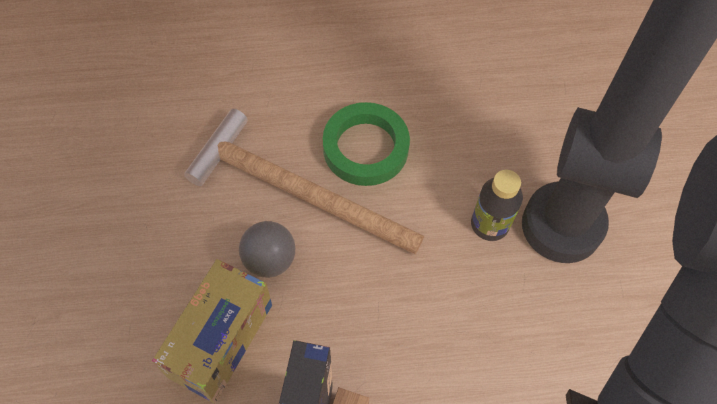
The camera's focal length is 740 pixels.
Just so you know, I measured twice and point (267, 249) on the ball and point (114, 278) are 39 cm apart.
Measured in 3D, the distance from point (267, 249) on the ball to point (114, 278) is 39 cm.
